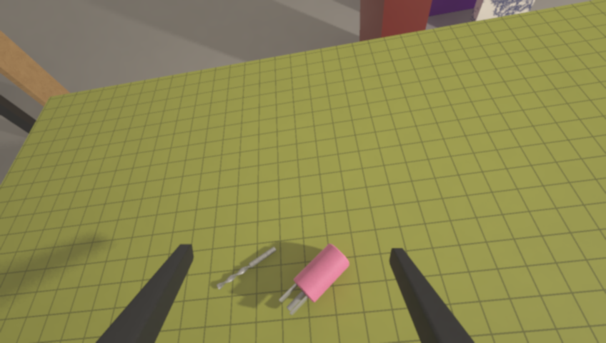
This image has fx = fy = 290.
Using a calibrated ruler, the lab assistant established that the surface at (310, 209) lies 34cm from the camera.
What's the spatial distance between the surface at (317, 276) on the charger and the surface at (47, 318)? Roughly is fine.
31cm
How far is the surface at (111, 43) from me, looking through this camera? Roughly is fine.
259cm
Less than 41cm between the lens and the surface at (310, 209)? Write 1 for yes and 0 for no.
1
